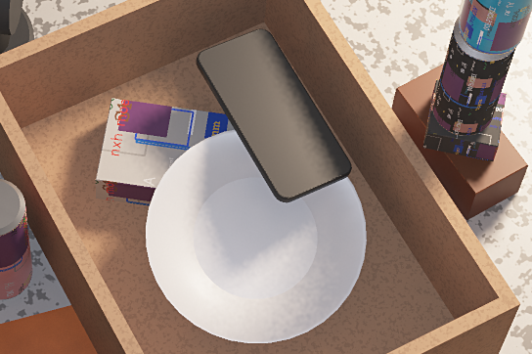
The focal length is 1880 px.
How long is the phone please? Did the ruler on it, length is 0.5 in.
It looks closer to 0.5 ft, so I'd double-check that 0.5 in.
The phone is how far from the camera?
5.3 ft
